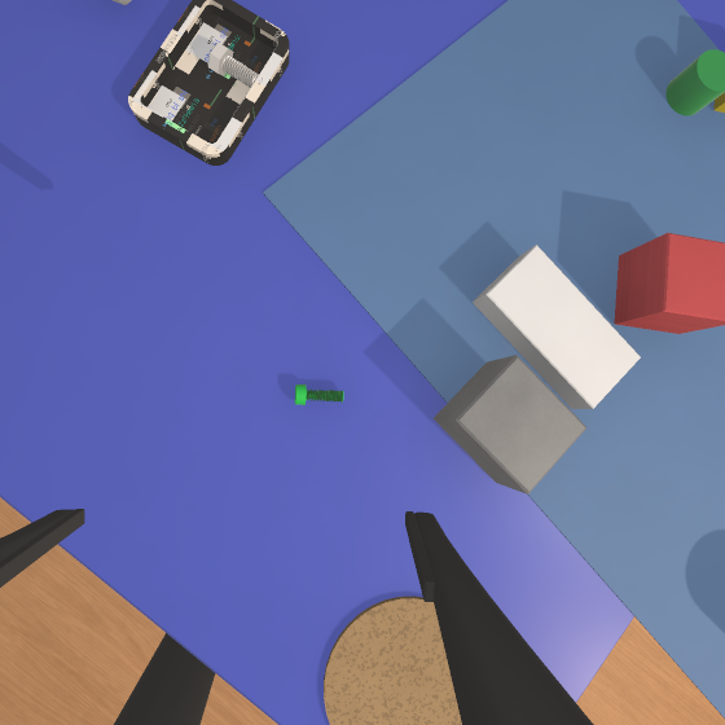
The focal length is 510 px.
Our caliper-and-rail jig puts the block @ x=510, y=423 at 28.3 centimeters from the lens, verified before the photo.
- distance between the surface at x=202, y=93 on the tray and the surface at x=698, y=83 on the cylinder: 33.1 centimeters
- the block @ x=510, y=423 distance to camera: 28.3 centimeters
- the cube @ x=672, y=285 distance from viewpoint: 30.4 centimeters
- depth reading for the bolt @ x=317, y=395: 31 centimeters
